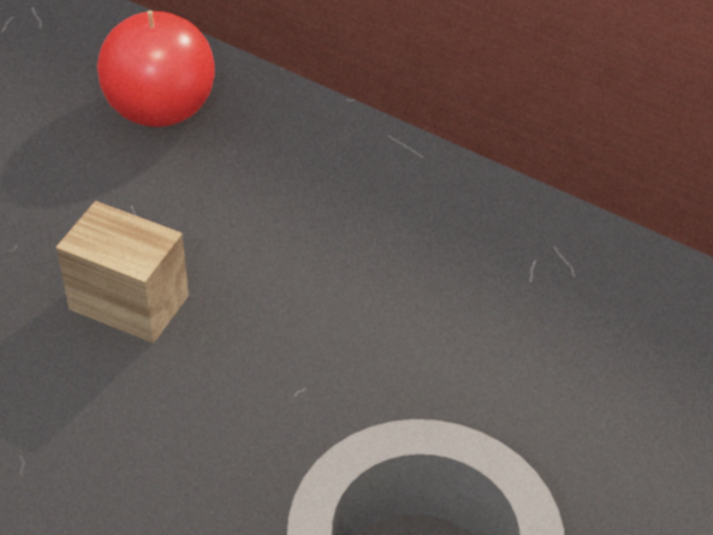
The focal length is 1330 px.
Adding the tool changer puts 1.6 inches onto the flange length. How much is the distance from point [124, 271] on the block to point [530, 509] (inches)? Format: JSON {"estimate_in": 8.7}
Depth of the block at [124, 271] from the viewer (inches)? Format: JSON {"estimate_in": 24.7}
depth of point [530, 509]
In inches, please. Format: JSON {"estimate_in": 21.4}
